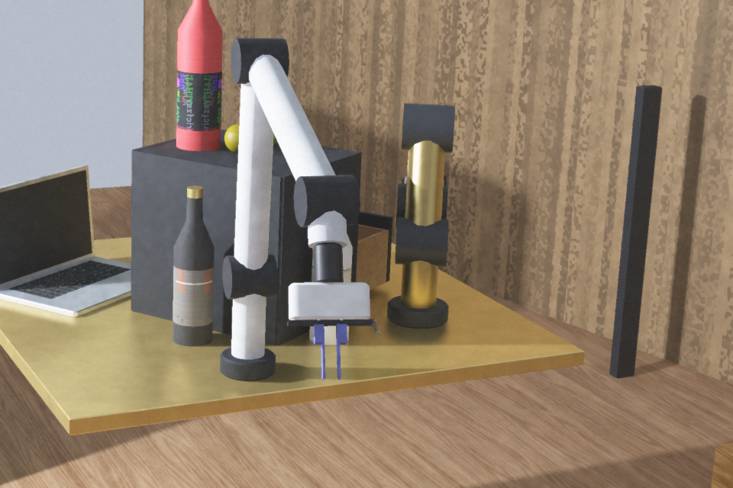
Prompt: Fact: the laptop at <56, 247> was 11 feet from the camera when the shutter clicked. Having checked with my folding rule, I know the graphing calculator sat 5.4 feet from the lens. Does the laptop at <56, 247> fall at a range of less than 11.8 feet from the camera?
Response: Yep.

